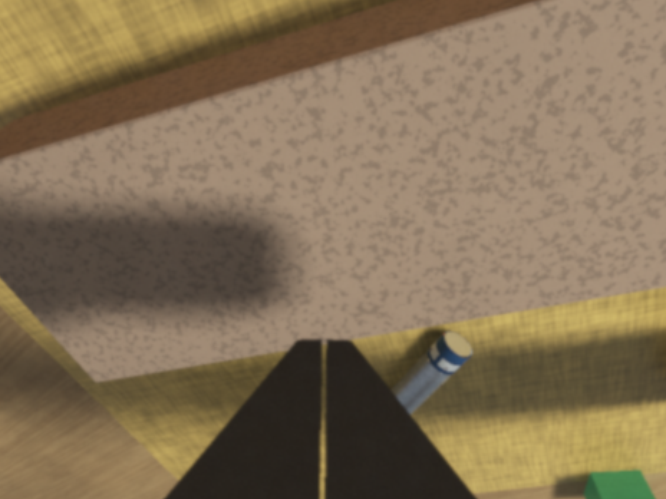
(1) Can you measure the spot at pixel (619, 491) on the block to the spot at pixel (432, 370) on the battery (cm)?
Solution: Approx. 19.9 cm.
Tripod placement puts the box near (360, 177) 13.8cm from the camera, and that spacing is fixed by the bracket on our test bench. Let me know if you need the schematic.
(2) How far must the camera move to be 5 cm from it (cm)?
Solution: 8.8 cm.
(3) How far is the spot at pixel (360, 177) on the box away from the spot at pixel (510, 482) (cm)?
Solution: Approx. 32.6 cm.
